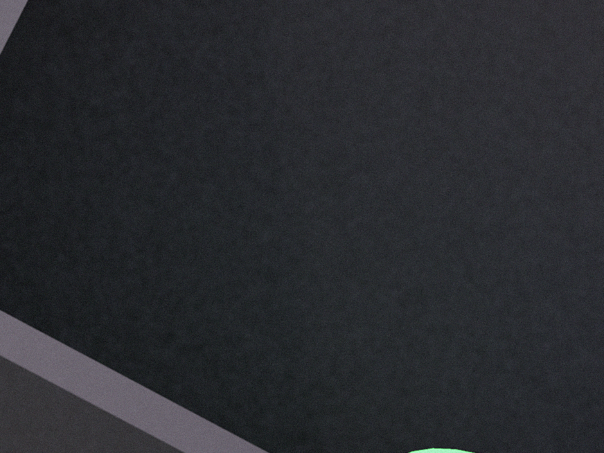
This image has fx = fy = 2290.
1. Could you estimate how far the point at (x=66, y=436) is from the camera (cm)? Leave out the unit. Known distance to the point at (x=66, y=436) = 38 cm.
38
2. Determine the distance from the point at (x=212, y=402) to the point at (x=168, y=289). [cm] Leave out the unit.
4.9
